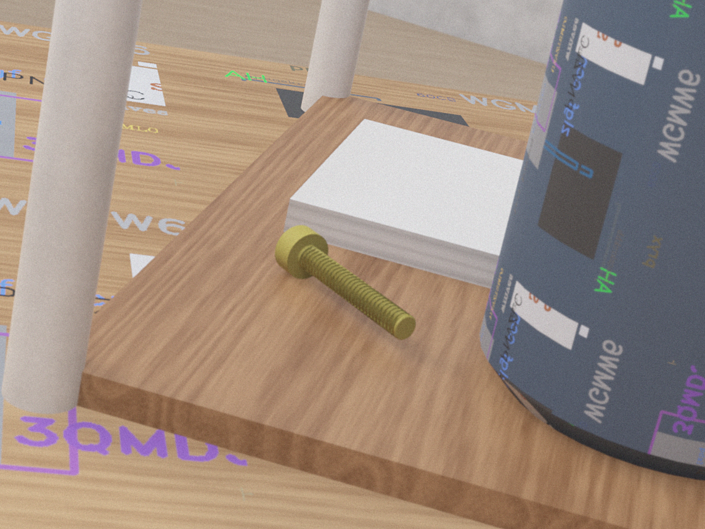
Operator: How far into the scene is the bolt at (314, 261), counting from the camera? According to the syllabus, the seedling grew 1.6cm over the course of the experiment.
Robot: Around 37.6cm.
